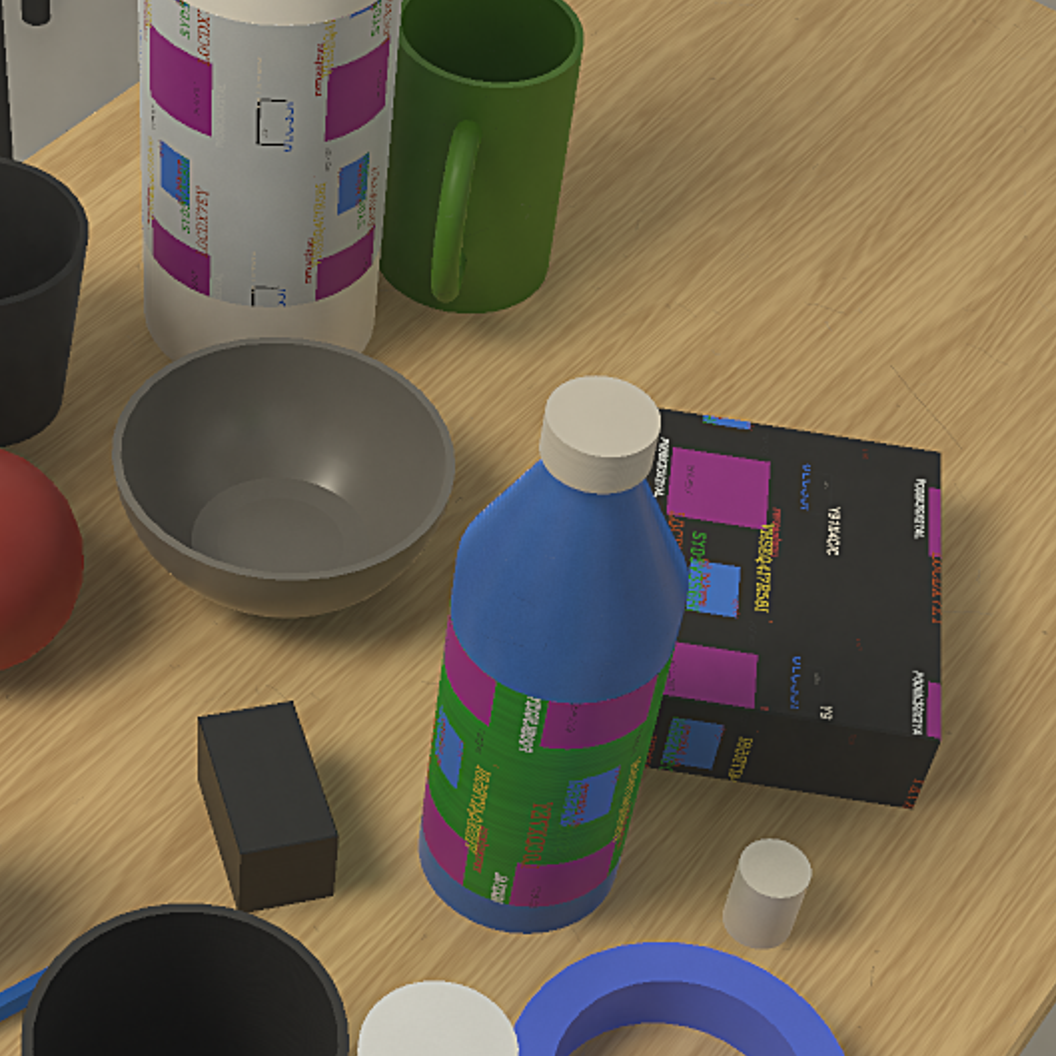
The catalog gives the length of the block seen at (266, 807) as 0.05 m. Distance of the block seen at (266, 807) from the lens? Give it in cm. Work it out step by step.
Physical size = 5.0 cm, as given
Endpoints: (239, 711), (296, 902)
Apparent size = √((296 - 239)² + (902 - 711)²) = 199 px
Focal length ≈ 2330 px
Distance from the camera = focal length × physical size / apparent size = 2330 × 5.0 / 199 = 58.5 cm
